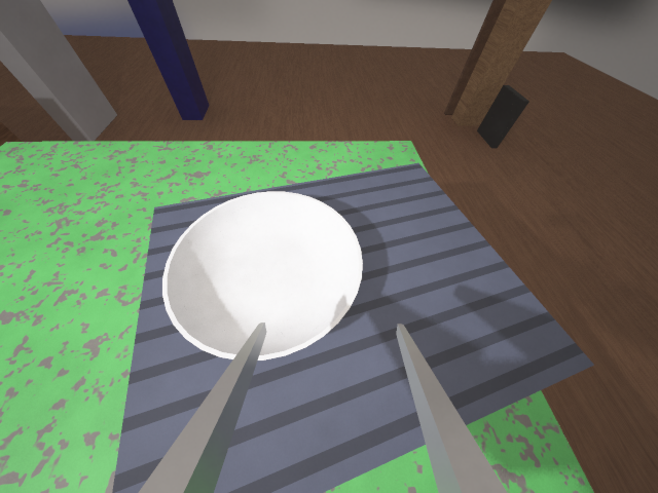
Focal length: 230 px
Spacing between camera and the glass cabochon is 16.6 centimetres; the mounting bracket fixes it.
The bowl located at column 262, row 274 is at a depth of 21 centimetres.
